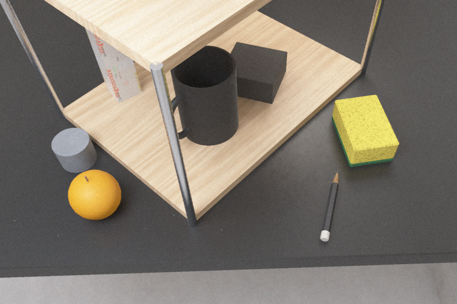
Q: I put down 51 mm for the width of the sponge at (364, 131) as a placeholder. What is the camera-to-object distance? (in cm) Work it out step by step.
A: True size ≈ 7.2 cm
Edge pixels: (339, 139), (388, 121)
Size in pixels = √((388 - 339)² + (139 - 121)²) = 52 px
Focal length ≈ 450 px
Distance from the camera = focal length · true size / size in pixels = 450 · 7.2 / 52 = 62.3 cm
